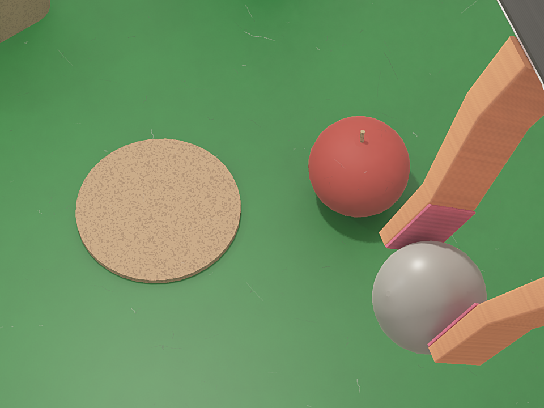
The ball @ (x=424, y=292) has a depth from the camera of 49.3 centimetres.
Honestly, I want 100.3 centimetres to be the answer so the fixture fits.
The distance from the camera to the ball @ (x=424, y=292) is 49.3 centimetres.
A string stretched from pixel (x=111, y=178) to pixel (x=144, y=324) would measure 10.3 centimetres.
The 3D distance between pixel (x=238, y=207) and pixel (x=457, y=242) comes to 13.7 centimetres.
